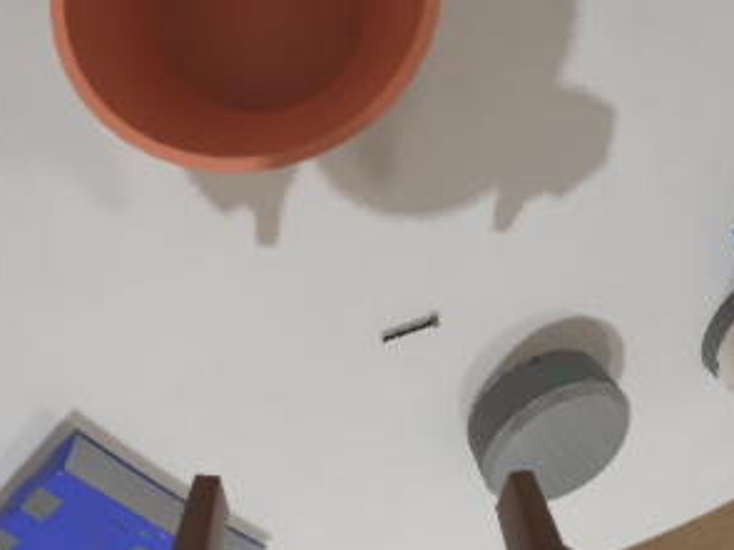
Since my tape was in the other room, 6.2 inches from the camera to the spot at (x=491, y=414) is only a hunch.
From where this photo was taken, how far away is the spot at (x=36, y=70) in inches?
5.5
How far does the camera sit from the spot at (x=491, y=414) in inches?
8.6
